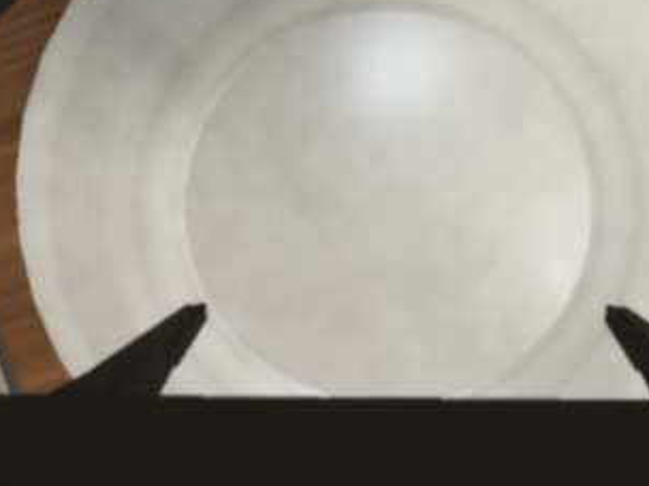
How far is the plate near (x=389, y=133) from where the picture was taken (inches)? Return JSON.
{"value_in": 9.3}
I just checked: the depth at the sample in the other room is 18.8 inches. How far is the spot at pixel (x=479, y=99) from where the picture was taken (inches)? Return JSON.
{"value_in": 9.1}
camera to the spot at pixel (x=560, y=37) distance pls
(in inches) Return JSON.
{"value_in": 8.5}
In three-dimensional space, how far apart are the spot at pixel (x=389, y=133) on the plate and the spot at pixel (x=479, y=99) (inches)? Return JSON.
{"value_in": 1.3}
